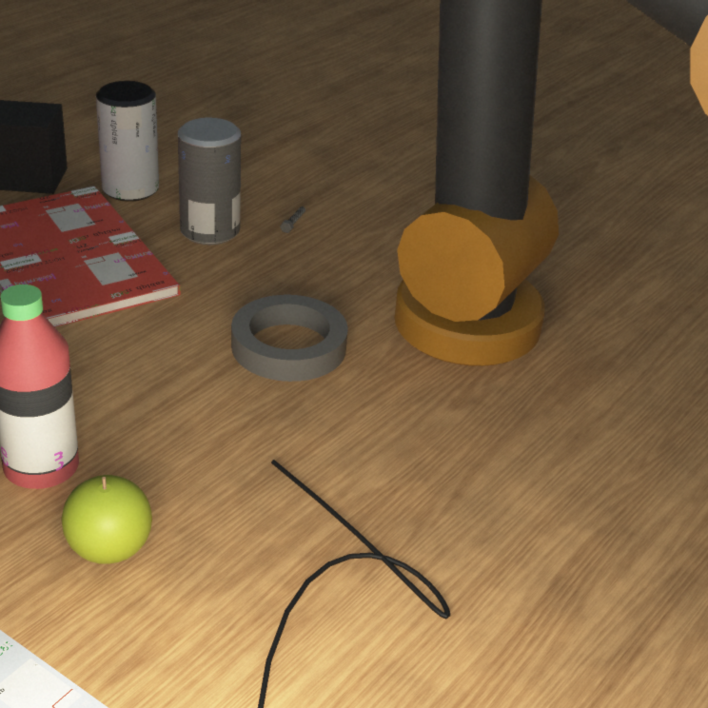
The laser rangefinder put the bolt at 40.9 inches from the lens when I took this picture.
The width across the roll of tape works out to 3.4 inches.
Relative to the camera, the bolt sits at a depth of 40.9 inches.
